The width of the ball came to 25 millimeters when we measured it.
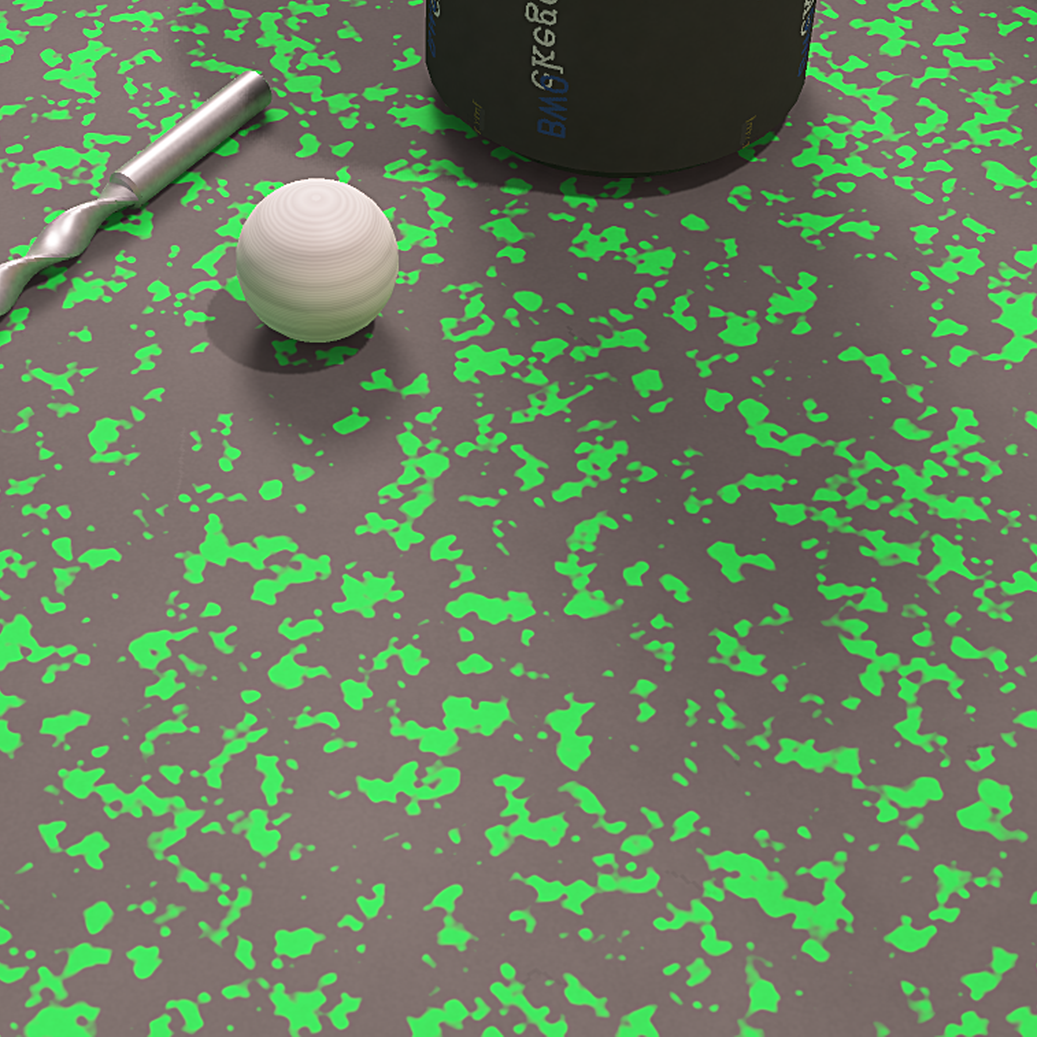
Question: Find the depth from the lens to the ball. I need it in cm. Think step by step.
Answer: Real size: about 2.5 cm (given)
Opposite edges: (236, 260), (397, 260)
Size in pixels = 397 - 236 = 161 px
Focal length: about 2710 px
Distance from the camera = focal length * real size / size in pixels = 2710 * 2.5 / 161 = 42.1 cm
